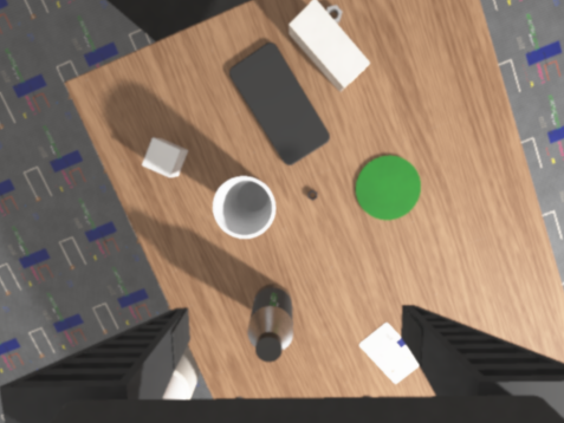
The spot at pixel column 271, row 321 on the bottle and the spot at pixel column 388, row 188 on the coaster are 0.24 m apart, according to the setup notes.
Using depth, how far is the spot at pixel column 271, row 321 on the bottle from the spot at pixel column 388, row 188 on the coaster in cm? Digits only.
24
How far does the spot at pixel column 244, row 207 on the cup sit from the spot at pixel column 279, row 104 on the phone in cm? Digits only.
14.7
